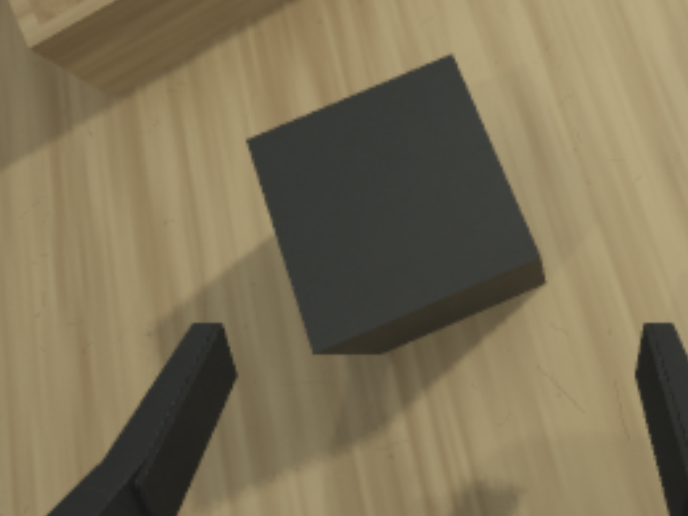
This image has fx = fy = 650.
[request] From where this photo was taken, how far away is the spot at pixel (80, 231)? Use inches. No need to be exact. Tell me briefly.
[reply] The camera depth at the spot at pixel (80, 231) is 8in.
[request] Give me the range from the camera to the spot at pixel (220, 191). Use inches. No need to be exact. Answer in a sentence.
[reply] The z-distance from the camera to the spot at pixel (220, 191) is 8in.
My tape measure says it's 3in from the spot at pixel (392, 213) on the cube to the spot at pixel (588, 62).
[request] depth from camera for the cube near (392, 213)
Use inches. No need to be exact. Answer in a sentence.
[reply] Relative to the camera, the cube near (392, 213) sits at a depth of 5in.
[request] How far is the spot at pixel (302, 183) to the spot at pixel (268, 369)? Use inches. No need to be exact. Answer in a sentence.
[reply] A string stretched from the spot at pixel (302, 183) to the spot at pixel (268, 369) would measure 2in.
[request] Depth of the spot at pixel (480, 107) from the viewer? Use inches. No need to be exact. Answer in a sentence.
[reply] The range from the camera to the spot at pixel (480, 107) is 6in.
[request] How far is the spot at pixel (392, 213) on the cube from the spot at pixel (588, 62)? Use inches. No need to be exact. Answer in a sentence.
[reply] The Euclidean distance from the spot at pixel (392, 213) on the cube to the spot at pixel (588, 62) measures 3in.
